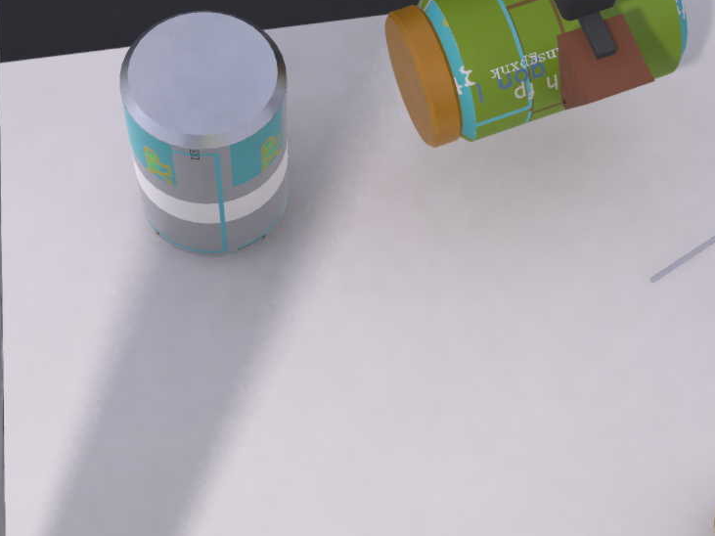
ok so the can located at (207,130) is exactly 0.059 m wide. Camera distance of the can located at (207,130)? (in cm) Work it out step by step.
Real size ≈ 5.9 cm, as given
Edge pixels: (128, 134), (286, 133)
Size in the image = √((286 − 128)² + (134 − 133)²) = 158 px
Focal length ≈ 1450 px
Distance from the camera = focal length × real size ÷ size in the image = 1450 × 5.9 ÷ 158 = 54.1 cm
